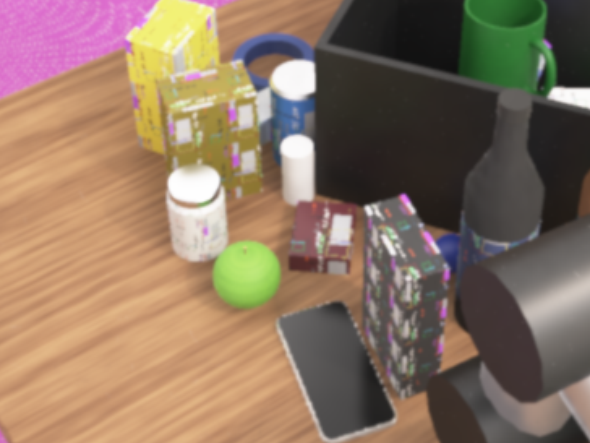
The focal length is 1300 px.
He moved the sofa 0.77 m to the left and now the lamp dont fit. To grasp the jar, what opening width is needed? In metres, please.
roughly 0.06 m

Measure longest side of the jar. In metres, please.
roughly 0.106 m

